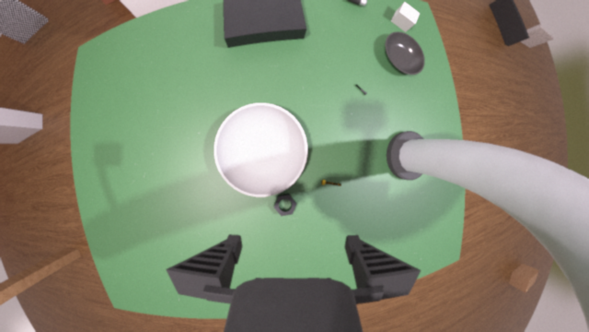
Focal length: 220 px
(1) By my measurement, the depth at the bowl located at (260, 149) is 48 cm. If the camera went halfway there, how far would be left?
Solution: 24 cm.
